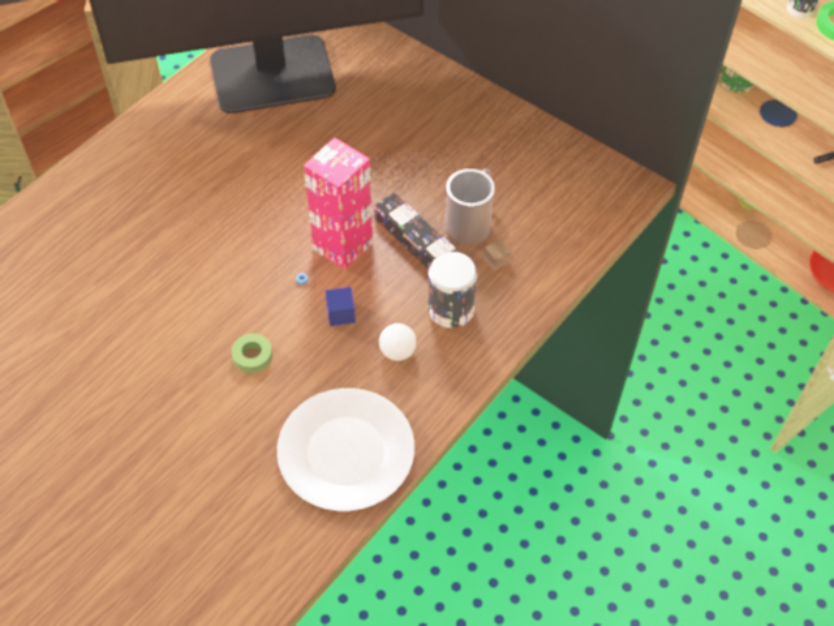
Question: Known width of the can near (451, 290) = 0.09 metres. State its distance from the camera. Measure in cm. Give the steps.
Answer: Real span ≈ 9.0 cm (given)
Opposite edges: (429, 289), (474, 289)
Span in pixels = 474 - 429 = 45 px
Focal length ≈ 1140 px
Depth = focal length · real span / span in pixels = 1140 · 9.0 / 45 = 228.0 cm
